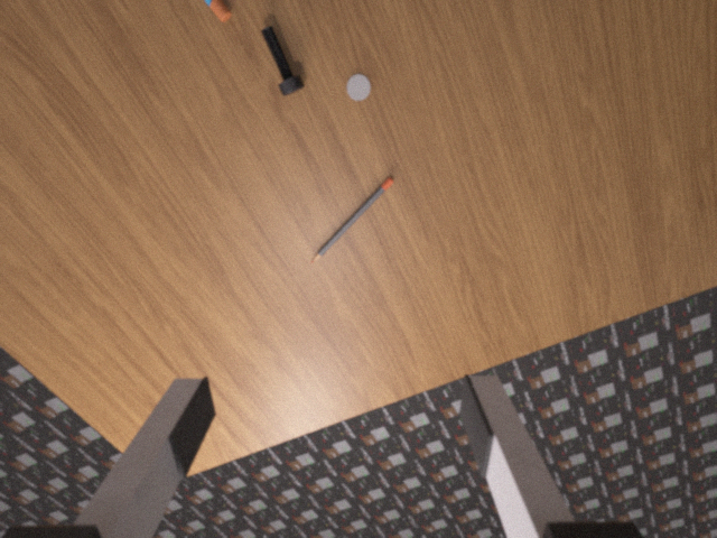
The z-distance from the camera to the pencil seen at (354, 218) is 388 millimeters.
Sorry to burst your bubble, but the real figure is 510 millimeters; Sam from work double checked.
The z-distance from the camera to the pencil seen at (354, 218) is 510 millimeters.
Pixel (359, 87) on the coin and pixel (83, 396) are 719 millimeters apart.
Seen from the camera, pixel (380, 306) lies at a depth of 585 millimeters.
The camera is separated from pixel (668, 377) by 2031 millimeters.
